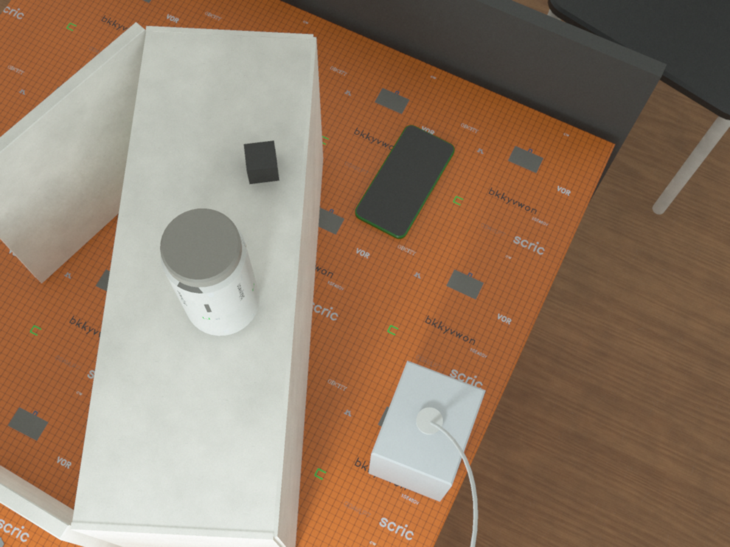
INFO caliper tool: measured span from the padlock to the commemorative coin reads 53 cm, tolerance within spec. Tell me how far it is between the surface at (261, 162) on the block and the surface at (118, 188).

Approx. 34 cm

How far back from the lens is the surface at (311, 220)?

Approx. 109.2 cm

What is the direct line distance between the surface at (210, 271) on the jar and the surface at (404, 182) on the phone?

Approx. 53.7 cm

